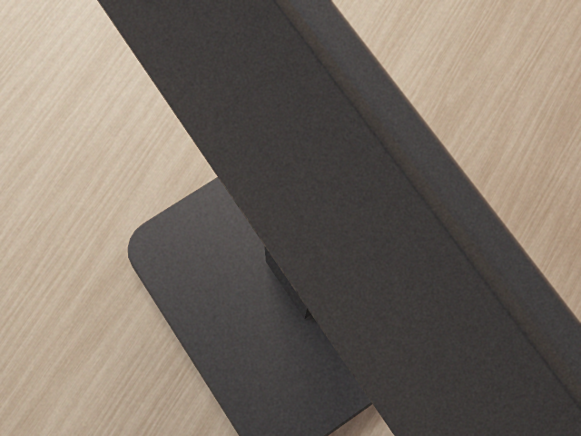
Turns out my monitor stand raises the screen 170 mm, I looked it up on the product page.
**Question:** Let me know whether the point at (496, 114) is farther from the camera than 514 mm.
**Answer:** Yes

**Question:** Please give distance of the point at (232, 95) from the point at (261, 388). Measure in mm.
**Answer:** 344 mm

